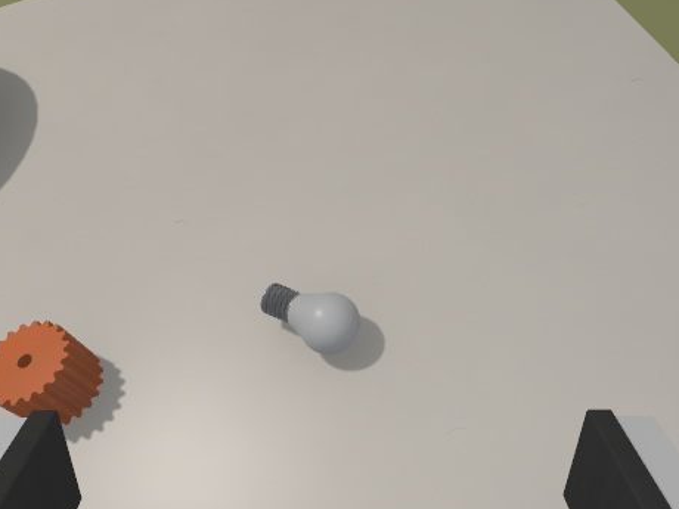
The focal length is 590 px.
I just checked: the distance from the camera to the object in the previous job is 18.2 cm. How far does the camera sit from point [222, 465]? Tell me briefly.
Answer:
It's roughly 19.1 cm from the lens.
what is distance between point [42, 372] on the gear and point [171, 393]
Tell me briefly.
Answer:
About 4.3 cm, straight-line.
